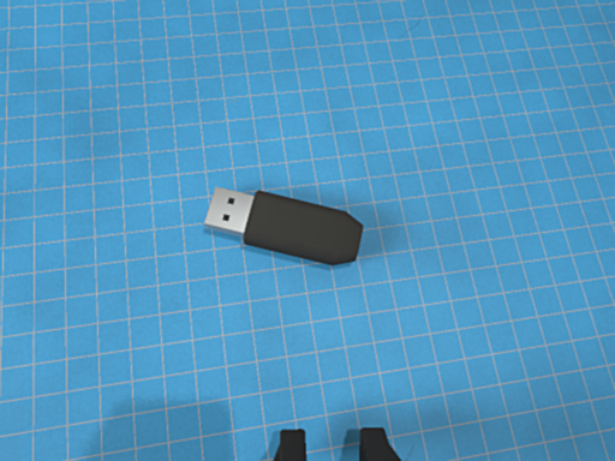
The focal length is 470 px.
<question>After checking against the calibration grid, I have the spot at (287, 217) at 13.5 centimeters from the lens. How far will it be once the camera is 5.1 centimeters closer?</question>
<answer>8.4 centimeters</answer>
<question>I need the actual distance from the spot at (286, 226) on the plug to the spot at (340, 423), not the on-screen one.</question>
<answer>5.6 centimeters</answer>
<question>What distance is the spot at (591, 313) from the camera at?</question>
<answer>14.4 centimeters</answer>
